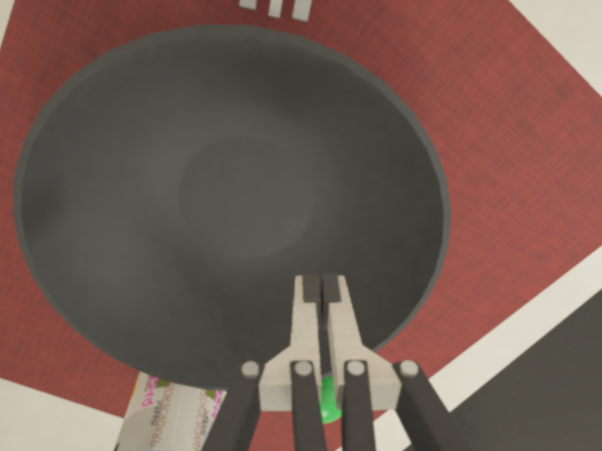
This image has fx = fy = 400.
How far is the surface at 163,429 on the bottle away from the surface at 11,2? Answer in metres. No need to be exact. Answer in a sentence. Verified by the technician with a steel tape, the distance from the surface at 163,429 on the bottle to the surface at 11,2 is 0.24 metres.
The stated value is 0.24 metres.

